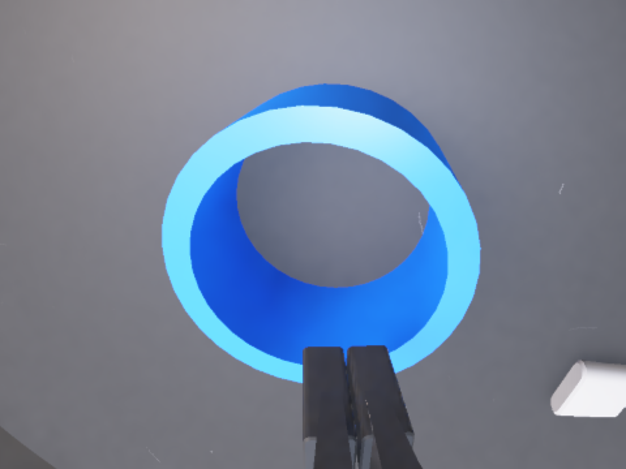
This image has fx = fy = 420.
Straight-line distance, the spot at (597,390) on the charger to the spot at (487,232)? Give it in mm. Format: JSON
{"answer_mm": 114}
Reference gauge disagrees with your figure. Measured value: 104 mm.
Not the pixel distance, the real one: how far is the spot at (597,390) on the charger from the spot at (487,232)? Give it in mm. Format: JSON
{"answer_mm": 104}
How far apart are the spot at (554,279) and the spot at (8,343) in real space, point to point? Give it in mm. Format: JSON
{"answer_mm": 318}
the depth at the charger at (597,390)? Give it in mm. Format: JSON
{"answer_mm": 155}
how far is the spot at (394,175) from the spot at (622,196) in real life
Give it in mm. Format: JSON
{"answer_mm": 91}
